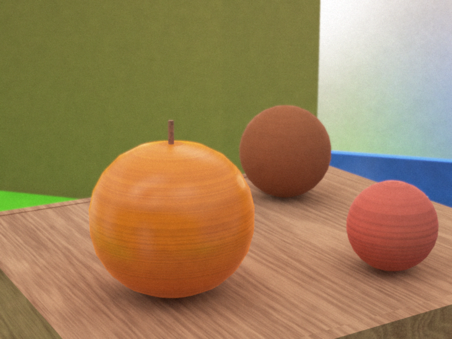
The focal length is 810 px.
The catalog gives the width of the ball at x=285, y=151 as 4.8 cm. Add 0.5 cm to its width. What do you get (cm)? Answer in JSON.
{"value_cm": 5.3}

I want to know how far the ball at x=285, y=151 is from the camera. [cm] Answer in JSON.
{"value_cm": 41.1}

